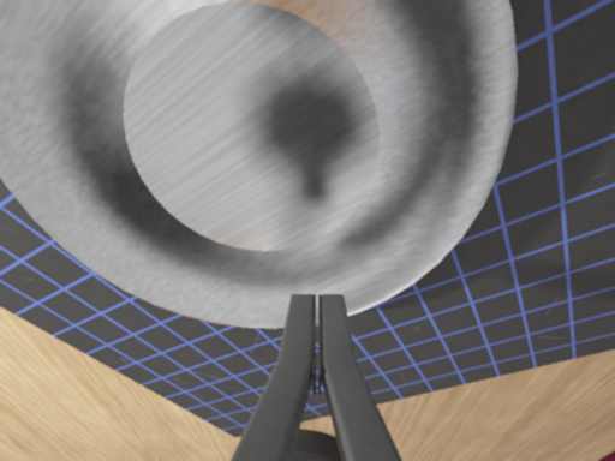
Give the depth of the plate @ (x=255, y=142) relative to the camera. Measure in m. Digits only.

0.109

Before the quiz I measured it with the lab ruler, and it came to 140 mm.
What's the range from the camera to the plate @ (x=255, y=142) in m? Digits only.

0.14

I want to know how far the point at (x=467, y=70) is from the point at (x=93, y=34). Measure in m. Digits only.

0.135

